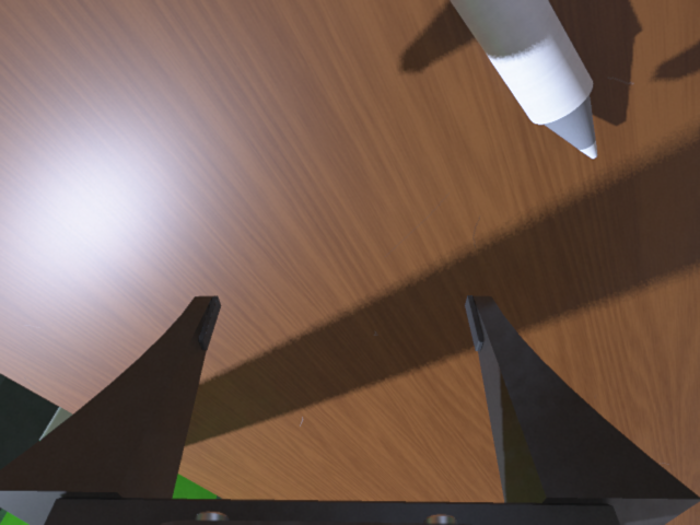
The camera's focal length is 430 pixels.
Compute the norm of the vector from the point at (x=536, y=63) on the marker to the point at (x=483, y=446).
25.3 centimeters
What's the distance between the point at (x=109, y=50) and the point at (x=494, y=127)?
12.2 centimeters
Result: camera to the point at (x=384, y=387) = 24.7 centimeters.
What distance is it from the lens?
24.7 centimeters
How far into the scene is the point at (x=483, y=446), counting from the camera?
28.8 centimeters
